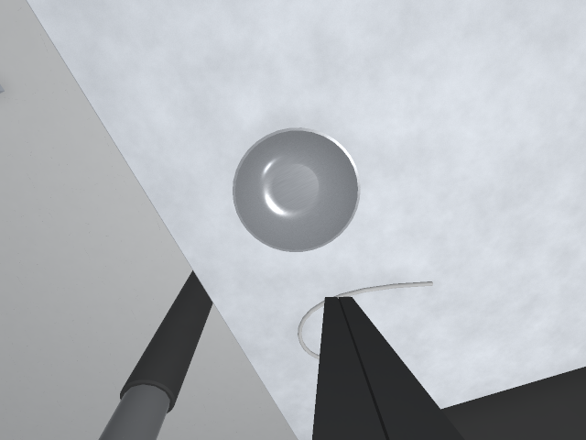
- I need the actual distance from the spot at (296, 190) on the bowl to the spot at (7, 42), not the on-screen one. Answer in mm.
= 1403
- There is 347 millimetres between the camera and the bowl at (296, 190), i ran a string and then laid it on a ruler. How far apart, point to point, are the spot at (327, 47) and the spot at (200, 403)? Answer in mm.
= 2060
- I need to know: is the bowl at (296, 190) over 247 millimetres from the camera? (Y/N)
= Y
